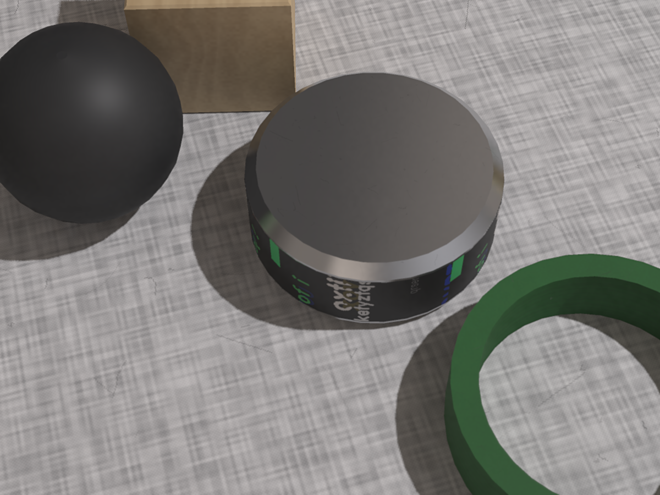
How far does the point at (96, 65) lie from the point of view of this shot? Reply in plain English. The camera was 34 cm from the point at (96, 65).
The distance between the lens and the point at (96, 65) is 34 cm.
